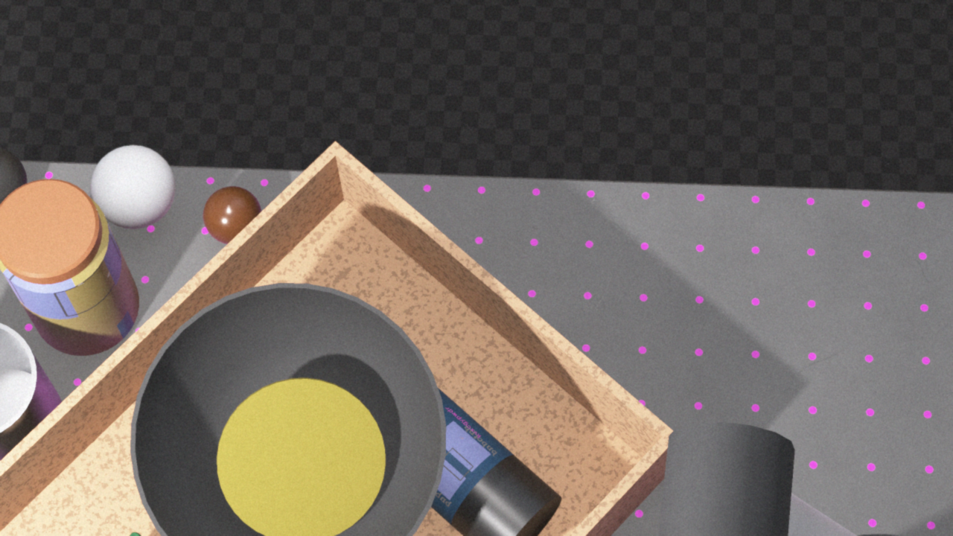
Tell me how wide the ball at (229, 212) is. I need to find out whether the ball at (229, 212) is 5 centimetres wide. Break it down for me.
Depth ≈ 147.2 cm
Edges: (207, 231), (248, 191)
Apparent span = √((248 − 207)² + (231 − 191)²) = 57 px
Focal length ≈ 2190 px
Real span = depth × apparent span / focal length = 147.2 × 57 / 2190 = 3.8 cm
